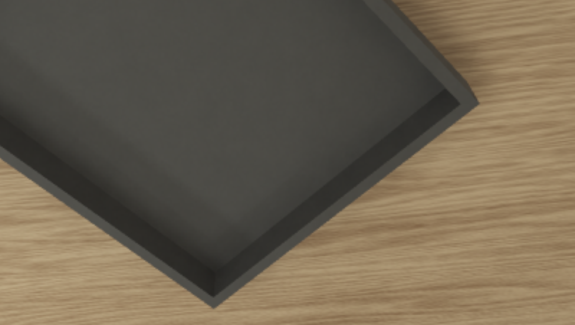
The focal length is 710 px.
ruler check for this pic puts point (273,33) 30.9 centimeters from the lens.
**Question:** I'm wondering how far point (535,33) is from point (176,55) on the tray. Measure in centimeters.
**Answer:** 15.8 centimeters

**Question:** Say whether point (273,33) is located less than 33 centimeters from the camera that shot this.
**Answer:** yep

